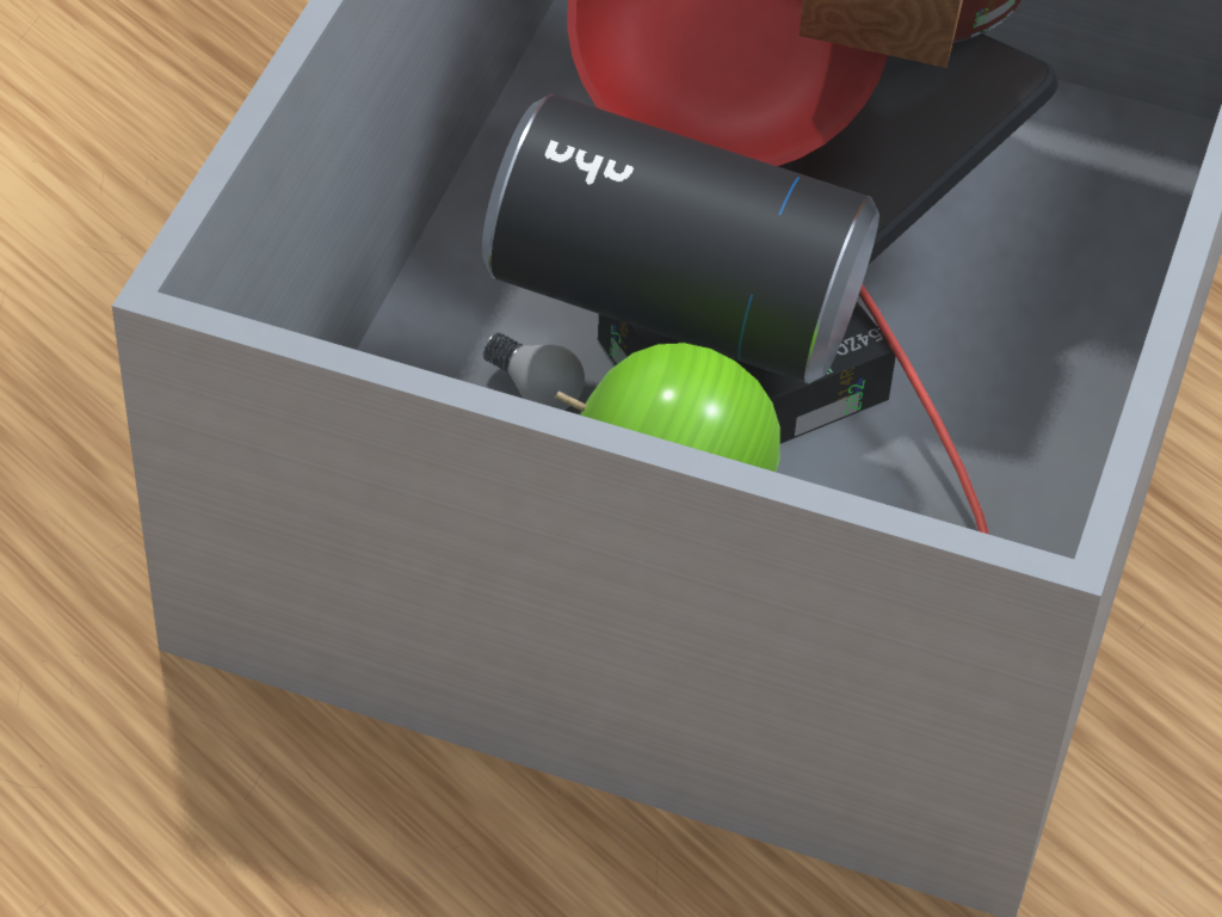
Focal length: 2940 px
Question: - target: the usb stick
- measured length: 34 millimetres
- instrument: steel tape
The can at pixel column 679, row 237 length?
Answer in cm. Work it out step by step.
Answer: Depth ≈ 97.9 cm
Edges: (496, 176), (857, 296)
Size in pixels = √((857 − 496)² + (296 − 176)²) = 380 px
Real size = depth × size in pixels / focal length = 97.9 × 380 / 2940 = 12.7 cm
